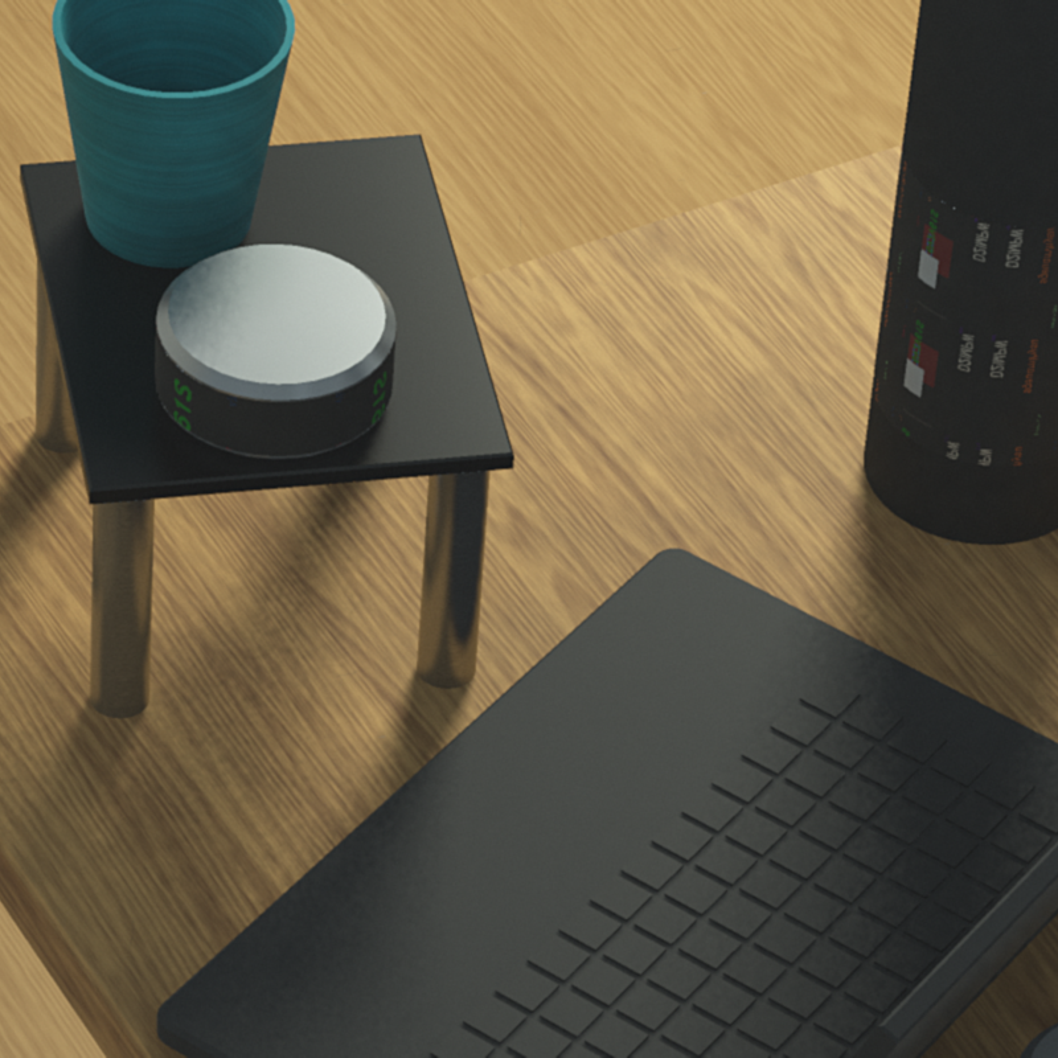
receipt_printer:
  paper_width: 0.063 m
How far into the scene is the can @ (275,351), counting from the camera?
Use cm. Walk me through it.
Real span ≈ 8.4 cm
Opposite edges: (155, 351), (394, 351)
Span in pixels = 394 − 155 = 239 px
Focal length ≈ 6270 px
Distance from the camera = focal length × real span ÷ span in pixels = 6270 × 8.4 ÷ 239 = 220.4 cm
